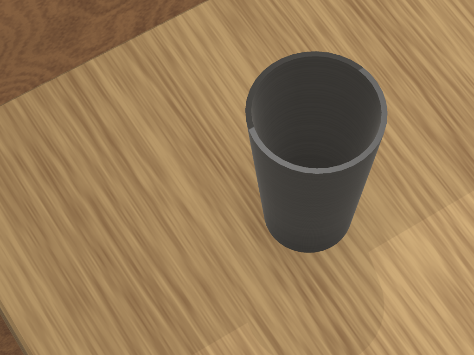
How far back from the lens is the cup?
~81 cm.
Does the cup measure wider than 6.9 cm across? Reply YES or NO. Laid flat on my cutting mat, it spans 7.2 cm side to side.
YES.
